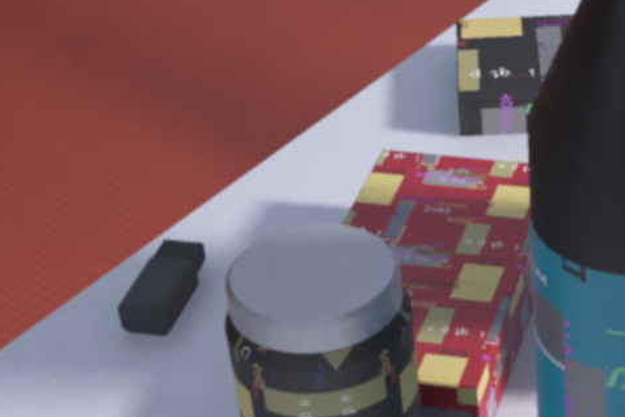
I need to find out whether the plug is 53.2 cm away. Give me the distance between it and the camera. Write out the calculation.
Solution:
Real span ~ 2.6 cm
Endpoints: (140, 272), (188, 302)
Span in pixels = sqrt((188 - 140)**2 + (302 - 272)**2) = 57 px
Focal length ~ 1630 px
Distance = focal length * real span / span in pixels = 1630 * 2.6 / 57 = 74.4 cm
